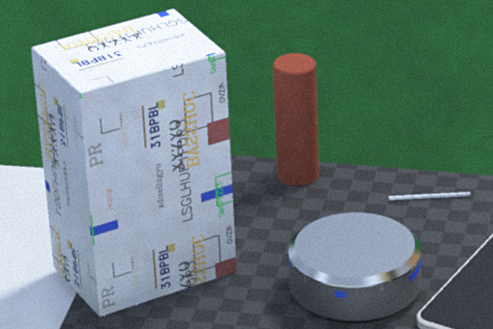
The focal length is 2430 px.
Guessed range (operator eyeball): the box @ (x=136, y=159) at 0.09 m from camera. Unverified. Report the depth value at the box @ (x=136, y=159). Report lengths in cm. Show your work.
Actual span ≈ 11.8 cm
Endpoints: (43, 172), (229, 153)
Span in pixels = sqrt((229 - 43)^2 + (172 - 153)^2) = 187 px
Depth = focal length * actual span / span in pixels = 2430 * 11.8 / 187 = 153.3 cm
